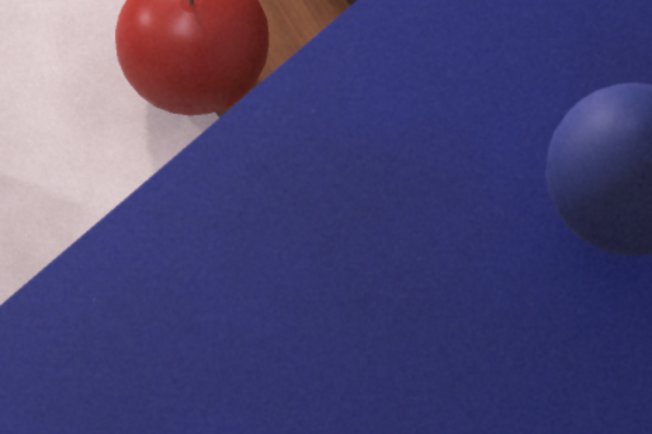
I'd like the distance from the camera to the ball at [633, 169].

The depth is 919mm.

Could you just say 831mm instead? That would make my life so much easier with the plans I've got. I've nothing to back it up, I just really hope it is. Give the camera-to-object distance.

The depth is 919mm.

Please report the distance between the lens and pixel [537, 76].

It's roughly 973mm from the lens.

